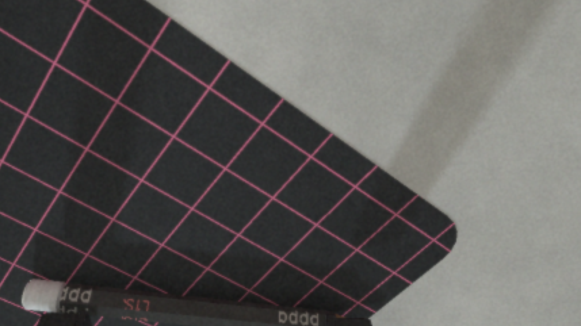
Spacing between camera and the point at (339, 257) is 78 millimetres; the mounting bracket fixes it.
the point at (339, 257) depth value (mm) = 78
